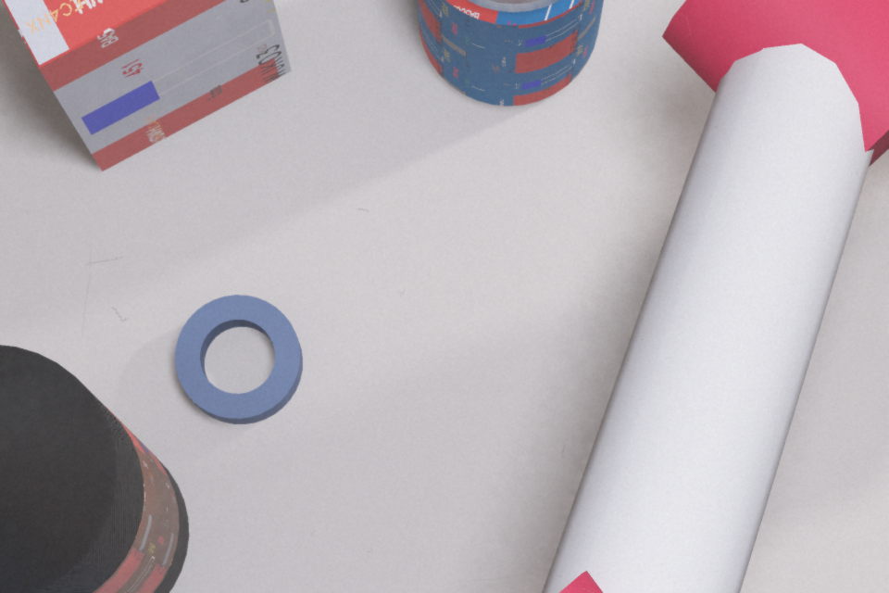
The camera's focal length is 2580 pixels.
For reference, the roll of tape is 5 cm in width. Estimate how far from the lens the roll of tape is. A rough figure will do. 104 cm.
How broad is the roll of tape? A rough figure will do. 5 cm.
